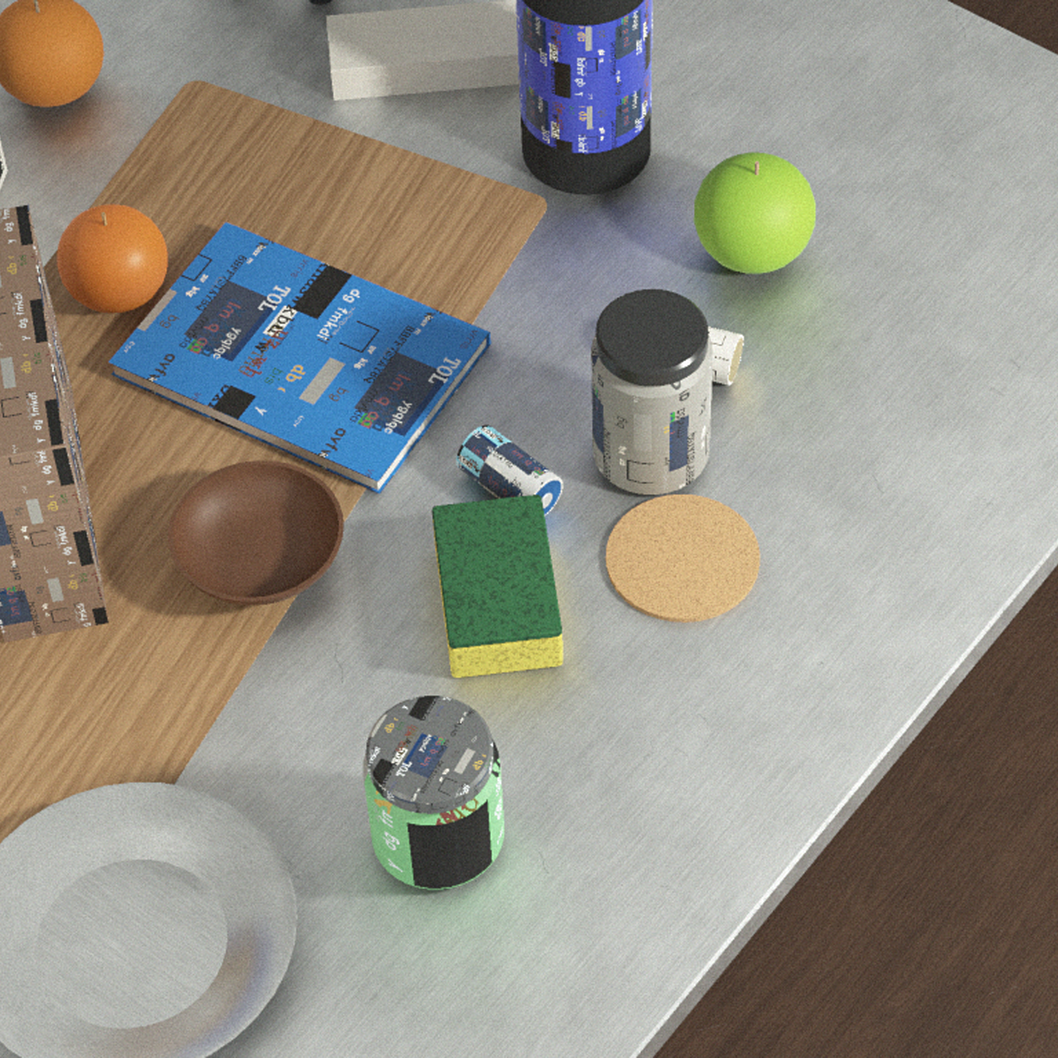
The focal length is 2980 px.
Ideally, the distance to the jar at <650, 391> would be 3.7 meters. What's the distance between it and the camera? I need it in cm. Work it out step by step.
Physical size: about 13.1 cm
Endpoints: (651, 289), (651, 493)
Size in pixels = 493 - 289 = 204 px
Depth = focal length * physical size / size in pixels = 2980 * 13.1 / 204 = 191.4 cm
